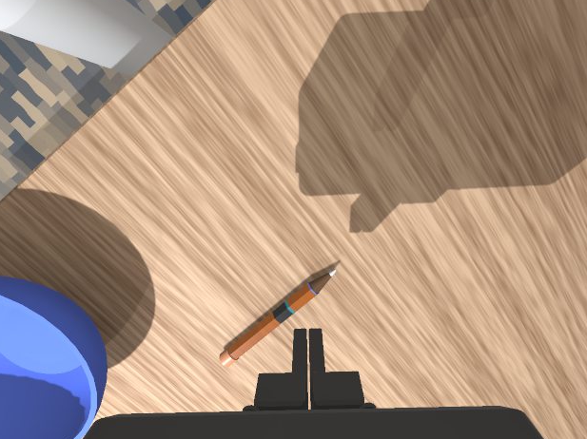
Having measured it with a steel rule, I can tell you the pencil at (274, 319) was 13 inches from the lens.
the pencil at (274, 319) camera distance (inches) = 13
